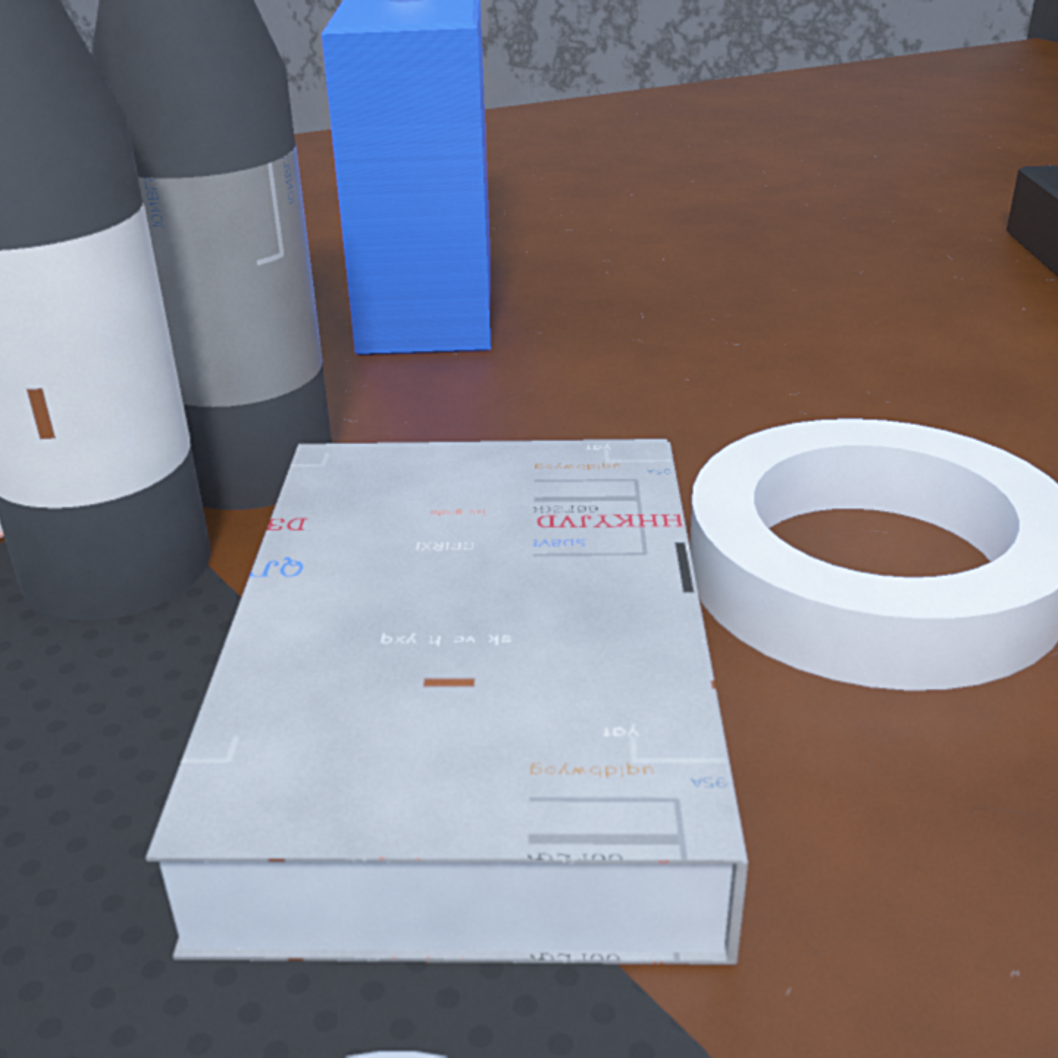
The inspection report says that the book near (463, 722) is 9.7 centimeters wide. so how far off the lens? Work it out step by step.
Actual size ≈ 9.7 cm (your figure)
Edge pixels: (204, 701), (716, 701)
Size in pixels = 716 − 204 = 512 px
Focal length ≈ 1190 px
Distance = focal length × actual size / size in pixels = 1190 × 9.7 / 512 = 22.5 cm
